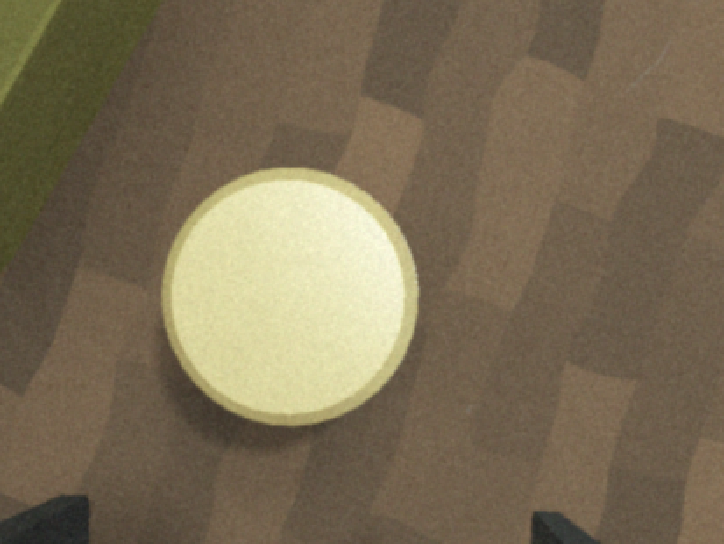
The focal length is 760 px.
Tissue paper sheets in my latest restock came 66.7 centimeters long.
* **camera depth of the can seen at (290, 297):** 21.6 centimeters
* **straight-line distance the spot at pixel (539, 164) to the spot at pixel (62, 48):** 19.2 centimeters
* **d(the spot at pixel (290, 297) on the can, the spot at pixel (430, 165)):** 13 centimeters
